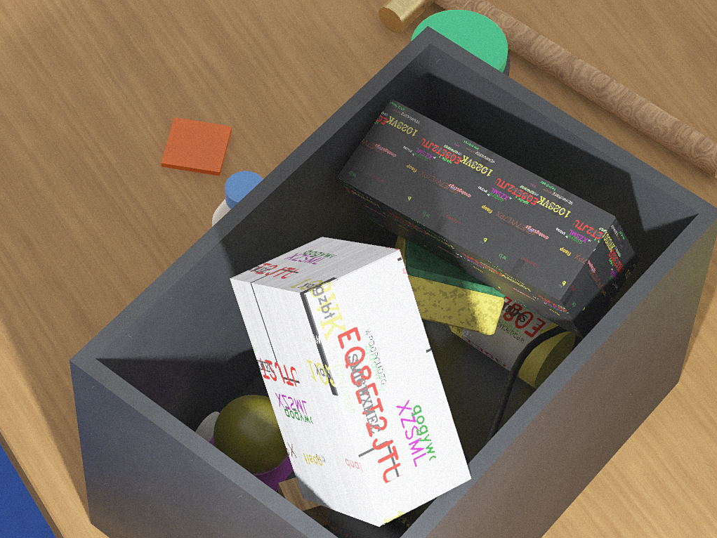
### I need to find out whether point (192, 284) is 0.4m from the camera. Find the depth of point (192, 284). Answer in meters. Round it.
1.6m

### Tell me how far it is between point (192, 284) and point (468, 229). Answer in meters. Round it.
0.2m

